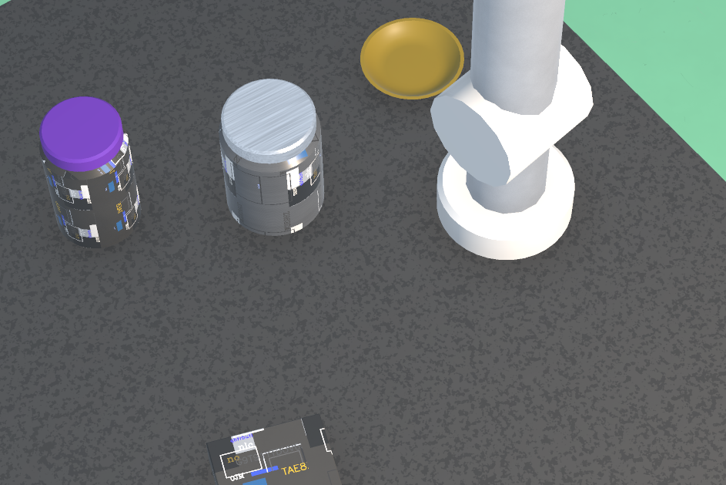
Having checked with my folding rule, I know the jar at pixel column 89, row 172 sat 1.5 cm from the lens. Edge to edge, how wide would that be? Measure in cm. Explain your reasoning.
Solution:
1.5 cm can't be right, so I'll go by the picture.
Depth ~ 150.8 cm
Endpoints: (47, 182), (131, 161)
Span in pixels = sqrt((131 - 47)**2 + (182 - 161)**2) = 87 px
Focal length ~ 2010 px
Physical span = depth * span in pixels / focal length = 150.8 * 87 / 2010 = 6.5 cm
